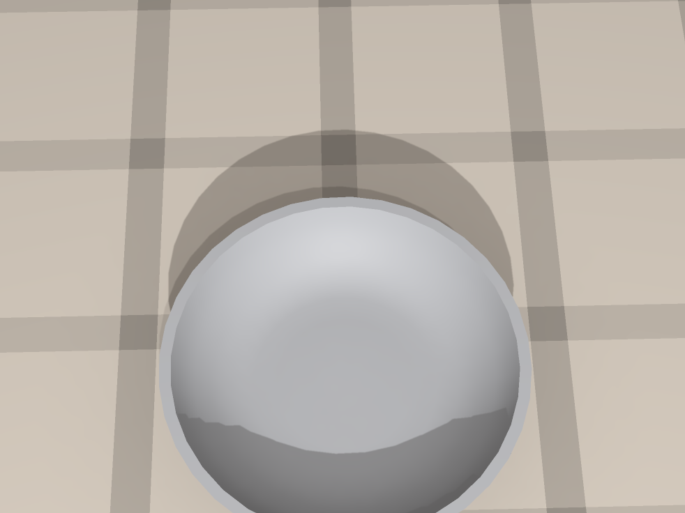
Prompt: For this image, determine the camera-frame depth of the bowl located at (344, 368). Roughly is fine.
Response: Roughly 33 centimeters

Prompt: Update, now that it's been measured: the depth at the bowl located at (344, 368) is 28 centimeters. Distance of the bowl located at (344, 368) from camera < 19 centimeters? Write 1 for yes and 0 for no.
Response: 0

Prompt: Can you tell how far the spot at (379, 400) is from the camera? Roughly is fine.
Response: Roughly 28 centimeters

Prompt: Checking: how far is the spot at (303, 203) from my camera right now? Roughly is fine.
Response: Roughly 28 centimeters

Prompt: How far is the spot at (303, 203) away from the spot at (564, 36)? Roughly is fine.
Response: Roughly 9 centimeters

